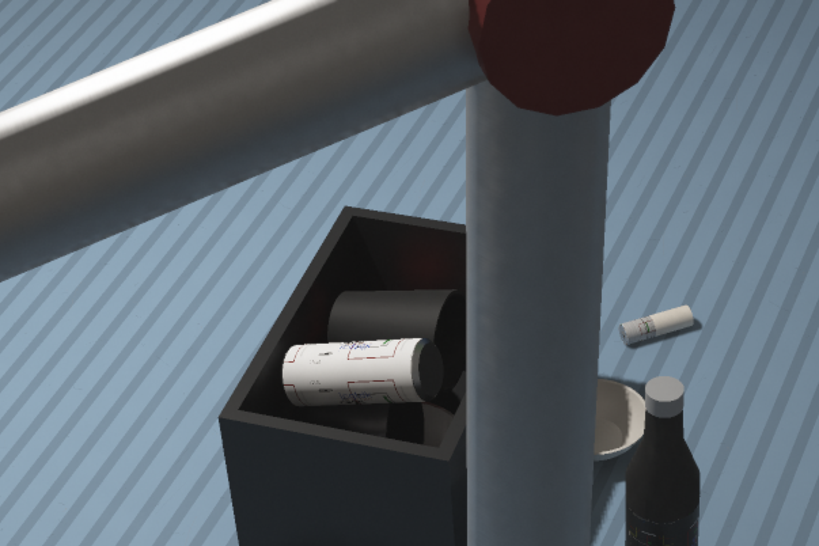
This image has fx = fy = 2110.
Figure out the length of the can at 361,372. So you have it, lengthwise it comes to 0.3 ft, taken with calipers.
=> No need to estimate: it's 0.3 ft.
